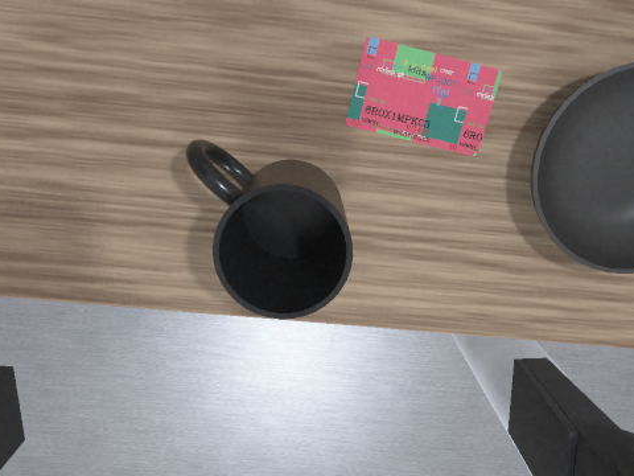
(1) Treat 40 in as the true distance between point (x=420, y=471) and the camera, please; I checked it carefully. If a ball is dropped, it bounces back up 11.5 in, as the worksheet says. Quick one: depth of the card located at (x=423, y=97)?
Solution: 11.8 in
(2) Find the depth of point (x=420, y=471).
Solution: 40 in
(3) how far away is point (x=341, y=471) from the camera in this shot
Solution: 40 in
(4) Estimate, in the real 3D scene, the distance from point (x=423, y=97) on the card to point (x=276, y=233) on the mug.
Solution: 4.2 in
